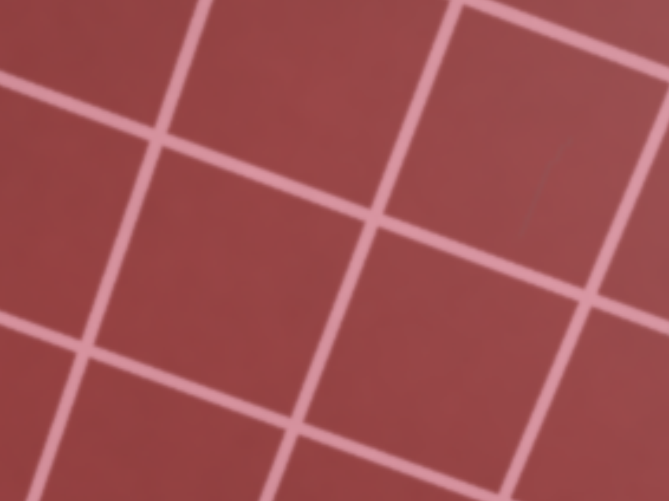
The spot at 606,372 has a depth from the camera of 125 millimeters.
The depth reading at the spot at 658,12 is 121 millimeters.
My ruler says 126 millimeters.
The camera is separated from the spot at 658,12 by 126 millimeters.
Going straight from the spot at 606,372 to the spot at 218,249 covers 45 millimeters.
